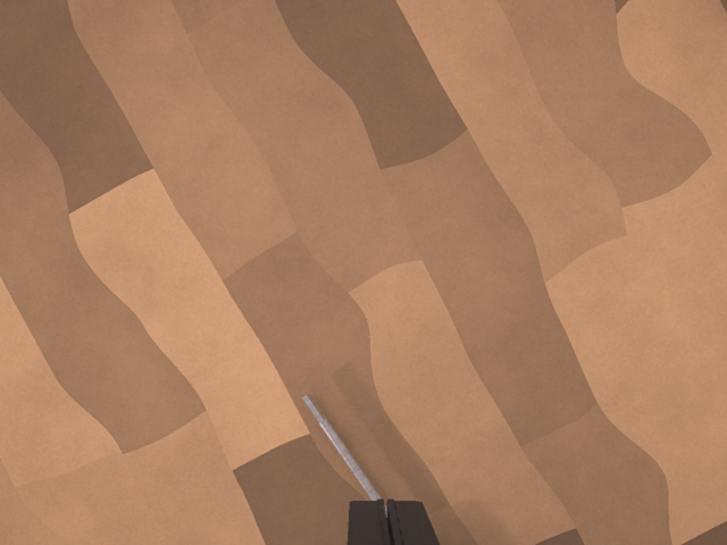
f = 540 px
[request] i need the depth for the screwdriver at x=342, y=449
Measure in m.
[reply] 0.175 meters
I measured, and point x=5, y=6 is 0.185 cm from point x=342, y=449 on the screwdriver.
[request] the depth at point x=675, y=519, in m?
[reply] 0.188 meters
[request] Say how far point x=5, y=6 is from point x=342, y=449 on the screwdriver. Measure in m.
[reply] About 0.185 meters, going by the photo. Is 0.185 cm a typo?
